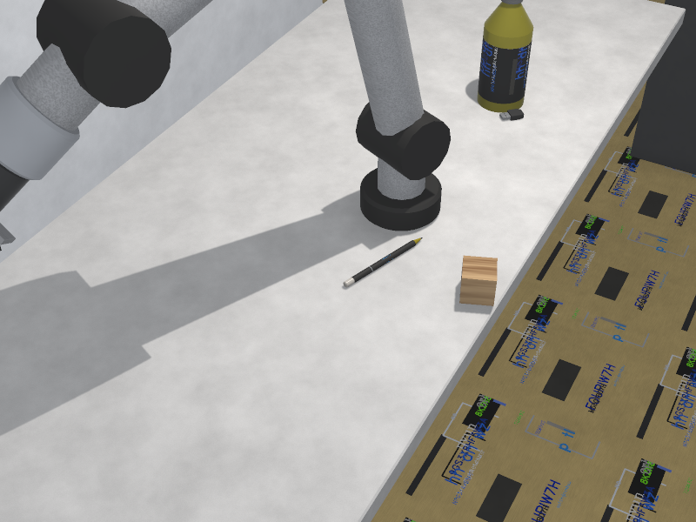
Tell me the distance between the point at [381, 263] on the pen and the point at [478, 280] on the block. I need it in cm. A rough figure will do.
Looks like 13 cm.
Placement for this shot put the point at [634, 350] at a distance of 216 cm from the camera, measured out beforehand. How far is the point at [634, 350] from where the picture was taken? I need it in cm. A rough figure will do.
The answer is 216 cm.
